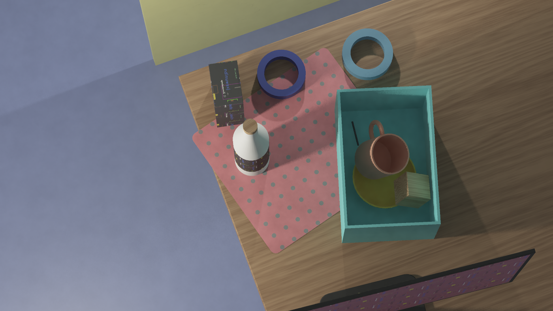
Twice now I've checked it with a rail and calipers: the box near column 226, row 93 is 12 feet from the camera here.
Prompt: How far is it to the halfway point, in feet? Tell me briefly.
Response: That would be 6 feet.

